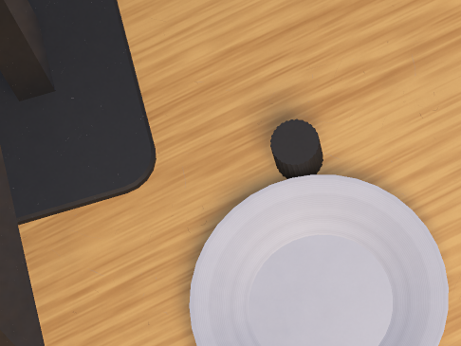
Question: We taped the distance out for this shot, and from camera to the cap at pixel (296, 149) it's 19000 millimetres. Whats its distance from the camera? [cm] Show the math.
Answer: 19000 millimetres can't be right, so I'll go by the picture.
Actual size ≈ 3.1 cm
Endpoints: (273, 154), (320, 142)
Size in the image = sqrt((320 - 273)^2 + (154 - 142)^2) = 49 px
Focal length ≈ 1820 px
Distance = focal length * actual size / size in the image = 1820 * 3.1 / 49 = 115.1 cm
